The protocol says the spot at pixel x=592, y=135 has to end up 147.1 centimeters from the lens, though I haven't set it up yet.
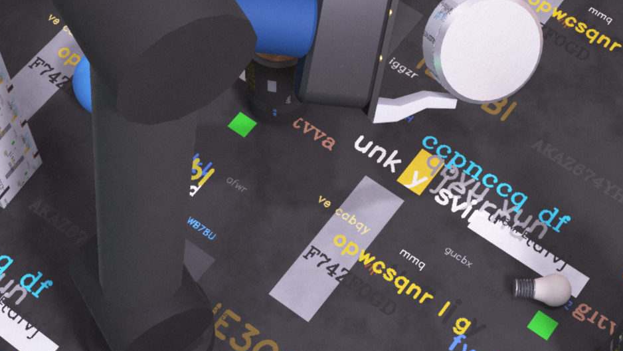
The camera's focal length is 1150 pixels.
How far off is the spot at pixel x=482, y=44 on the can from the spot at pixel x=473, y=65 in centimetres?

1.7 centimeters.

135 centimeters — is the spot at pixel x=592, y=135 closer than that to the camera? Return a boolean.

True

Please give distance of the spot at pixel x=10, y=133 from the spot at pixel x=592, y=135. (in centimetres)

54 centimeters.

